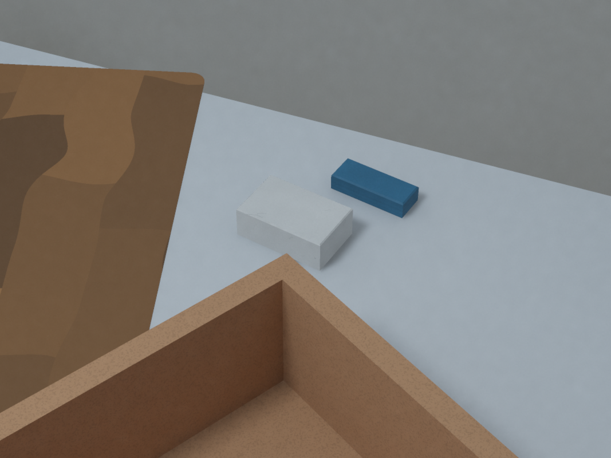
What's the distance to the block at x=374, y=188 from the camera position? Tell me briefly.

Roughly 27.4 inches from the viewpoint.

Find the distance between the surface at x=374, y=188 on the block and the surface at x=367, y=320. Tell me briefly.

Looks like 3.7 inches.

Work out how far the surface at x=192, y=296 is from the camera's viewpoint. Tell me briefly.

25.6 inches from the camera.

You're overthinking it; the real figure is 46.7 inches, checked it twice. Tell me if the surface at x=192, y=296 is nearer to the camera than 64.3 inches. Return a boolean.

True

